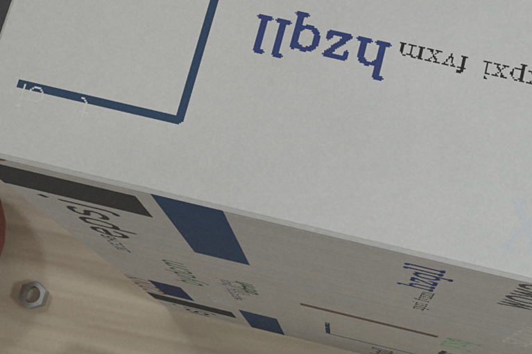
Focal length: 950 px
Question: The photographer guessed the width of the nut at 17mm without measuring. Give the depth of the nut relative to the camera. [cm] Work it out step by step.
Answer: Real size: about 1.2 cm
Endpoints: (22, 284), (43, 305)
Size in the image = sqrt((43 - 22)^2 + (305 - 284)^2) = 30 px
Distance from the camera = focal length * real size / size in the image = 950 * 1.2 / 30 = 38.0 cm
